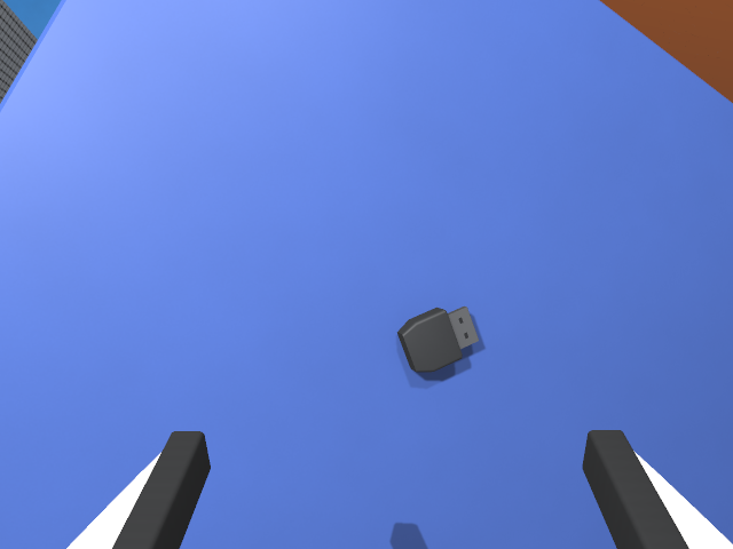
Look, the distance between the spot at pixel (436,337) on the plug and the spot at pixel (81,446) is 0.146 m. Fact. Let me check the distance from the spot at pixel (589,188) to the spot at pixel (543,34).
0.073 m
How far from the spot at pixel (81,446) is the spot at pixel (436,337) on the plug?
0.146 m
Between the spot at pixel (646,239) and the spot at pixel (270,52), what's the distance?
Straight line: 0.196 m.
